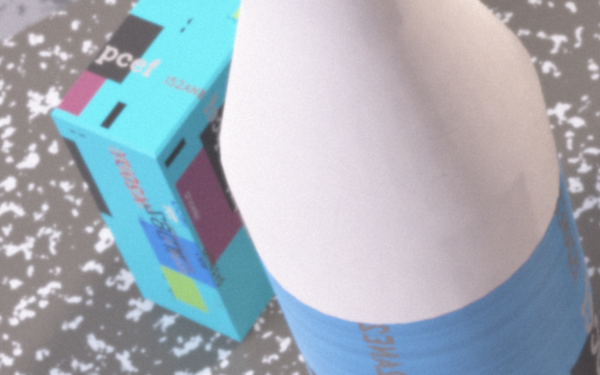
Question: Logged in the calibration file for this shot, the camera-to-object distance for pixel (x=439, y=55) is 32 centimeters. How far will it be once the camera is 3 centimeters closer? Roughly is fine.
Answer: 29 centimeters

